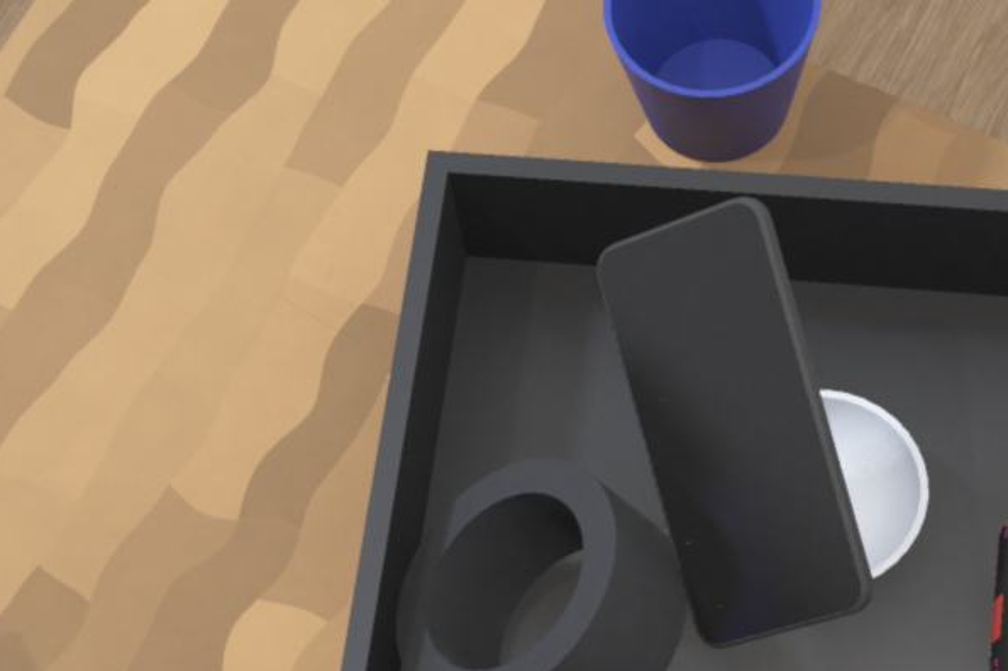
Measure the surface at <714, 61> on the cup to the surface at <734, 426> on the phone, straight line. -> Approximately 247 mm
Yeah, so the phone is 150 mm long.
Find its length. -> 150 mm
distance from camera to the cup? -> Approximately 1202 mm
